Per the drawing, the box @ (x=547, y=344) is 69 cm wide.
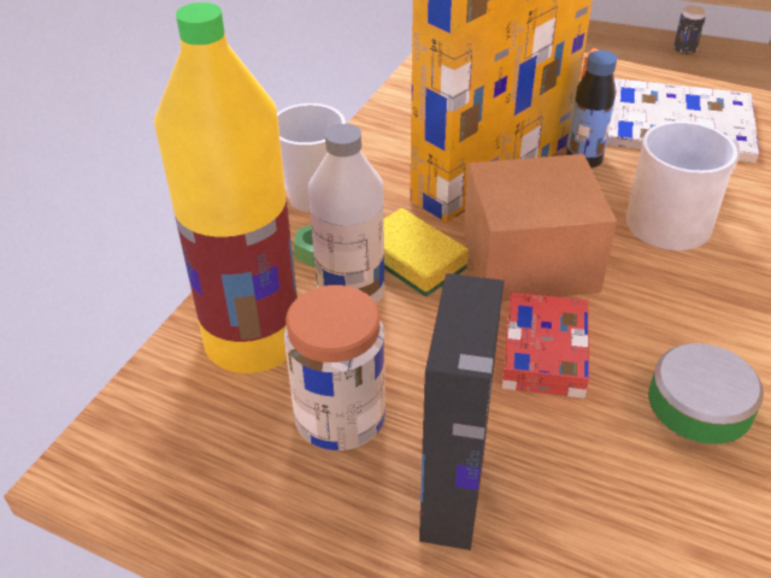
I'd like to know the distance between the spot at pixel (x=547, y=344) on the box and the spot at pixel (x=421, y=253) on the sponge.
158 mm
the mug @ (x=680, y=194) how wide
85 mm
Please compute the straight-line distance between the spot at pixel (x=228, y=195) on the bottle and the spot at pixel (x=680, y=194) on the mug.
440 mm
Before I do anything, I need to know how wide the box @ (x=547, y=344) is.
Roughly 69 mm. The 69 cm figure must have the wrong number or unit.
